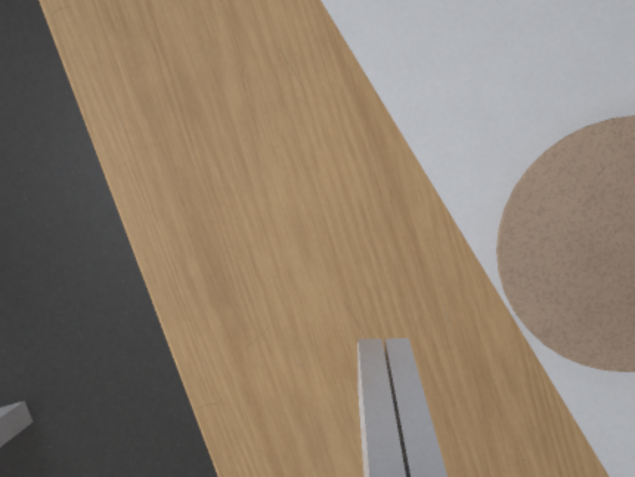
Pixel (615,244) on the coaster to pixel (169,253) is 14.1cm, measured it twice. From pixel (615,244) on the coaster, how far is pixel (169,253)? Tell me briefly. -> Straight-line distance, pixel (615,244) on the coaster to pixel (169,253): 14.1cm.
